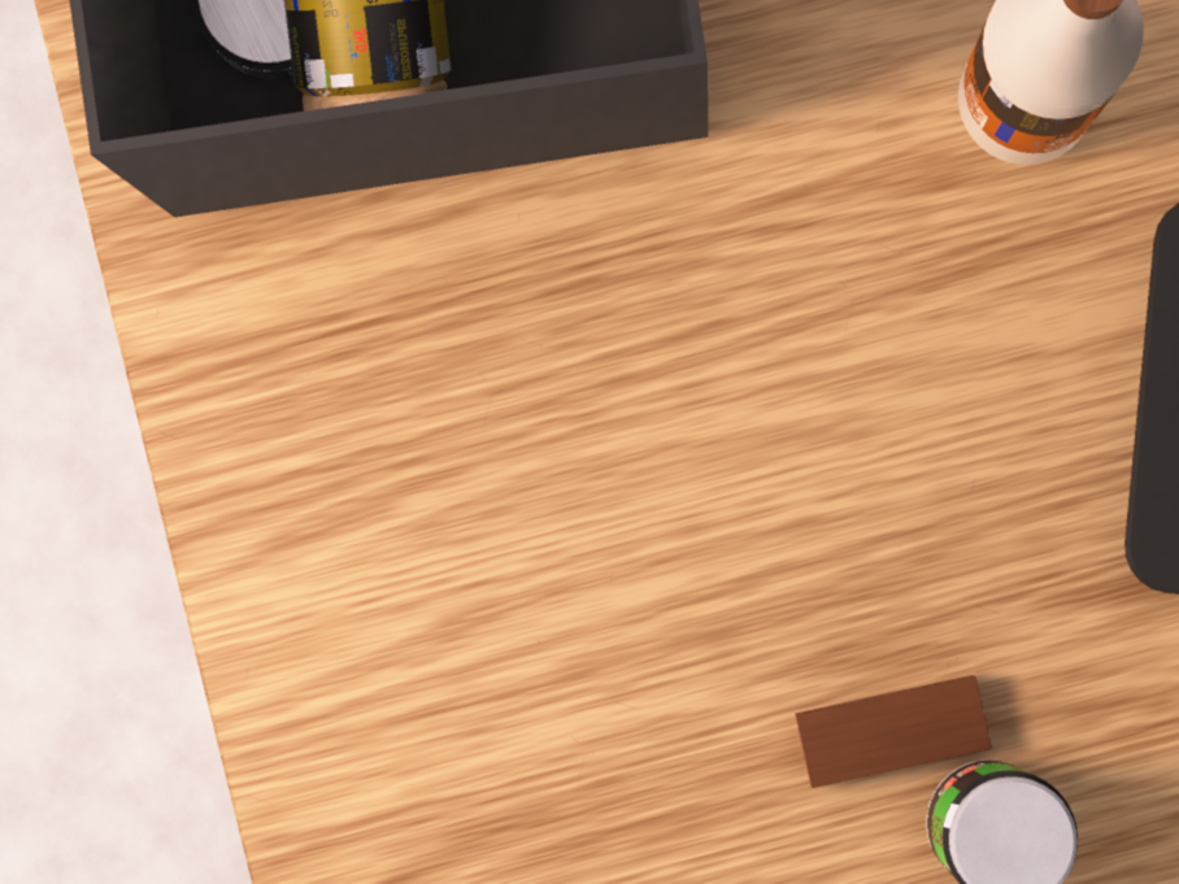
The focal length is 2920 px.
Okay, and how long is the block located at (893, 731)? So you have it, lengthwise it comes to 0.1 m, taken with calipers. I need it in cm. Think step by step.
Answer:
True size ≈ 10.0 cm (your figure)
There's nothing to calculate: the length is 10.0 cm.
